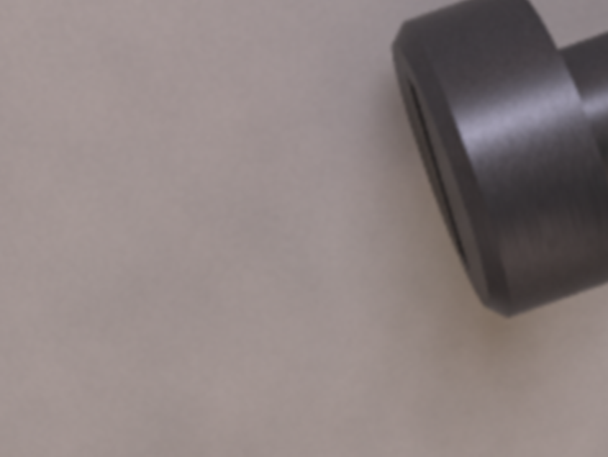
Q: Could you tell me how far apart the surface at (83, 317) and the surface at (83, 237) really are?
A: Approx. 1.2 cm
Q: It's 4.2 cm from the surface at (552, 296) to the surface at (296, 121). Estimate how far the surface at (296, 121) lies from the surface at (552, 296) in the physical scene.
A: 4.2 cm
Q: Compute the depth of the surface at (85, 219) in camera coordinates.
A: Approx. 16.7 cm
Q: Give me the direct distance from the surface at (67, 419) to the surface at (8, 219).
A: Approx. 3.2 cm
